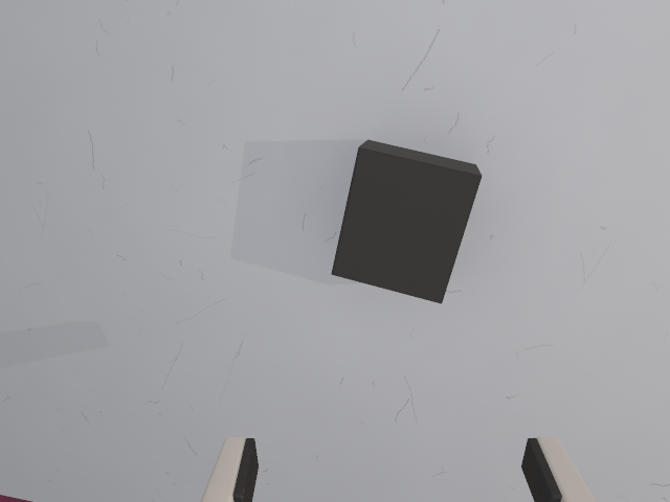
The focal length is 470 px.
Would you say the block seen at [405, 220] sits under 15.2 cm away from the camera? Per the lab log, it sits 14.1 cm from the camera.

Yes.

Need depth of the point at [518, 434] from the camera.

18.3 cm.

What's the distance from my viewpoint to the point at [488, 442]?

18.6 cm.

